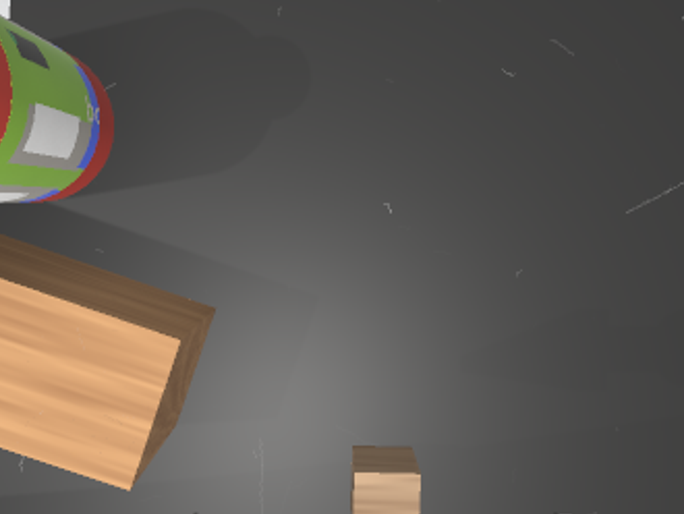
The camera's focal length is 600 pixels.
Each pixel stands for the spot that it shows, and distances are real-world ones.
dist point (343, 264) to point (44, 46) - 131 mm
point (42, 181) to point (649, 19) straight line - 237 mm
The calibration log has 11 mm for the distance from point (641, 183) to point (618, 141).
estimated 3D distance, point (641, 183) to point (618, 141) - 11 mm
